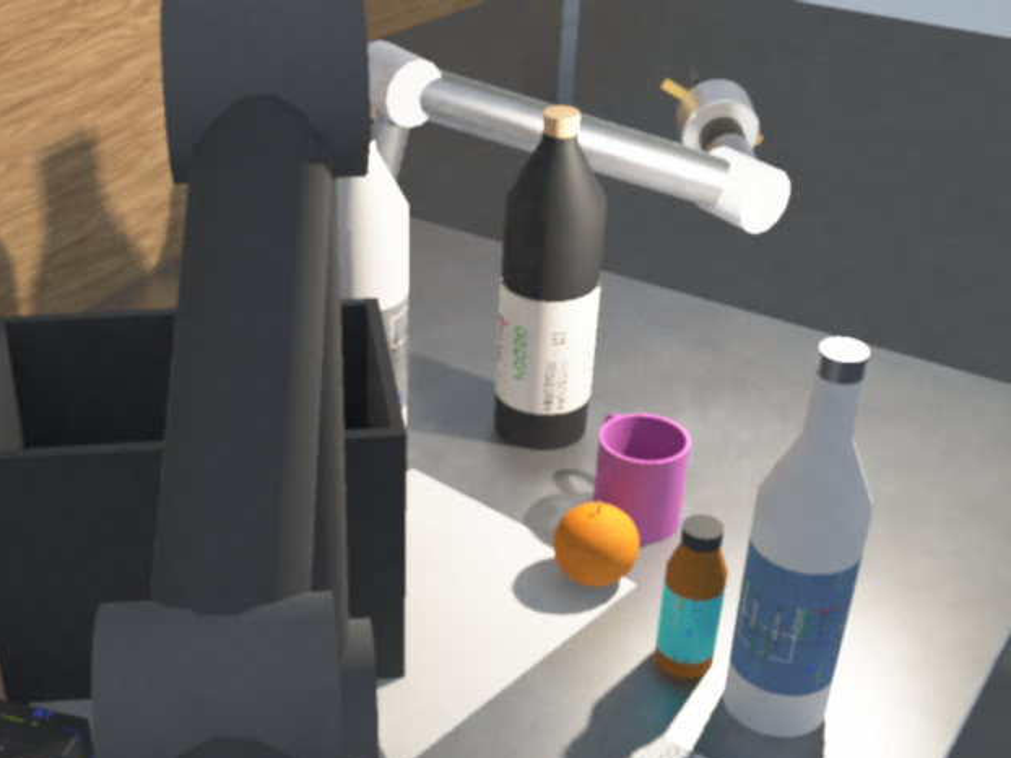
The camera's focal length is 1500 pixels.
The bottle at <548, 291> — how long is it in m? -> 0.3
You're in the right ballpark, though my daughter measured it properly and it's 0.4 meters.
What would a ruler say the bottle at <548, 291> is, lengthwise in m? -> 0.4
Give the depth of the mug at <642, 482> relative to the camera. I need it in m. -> 1.6
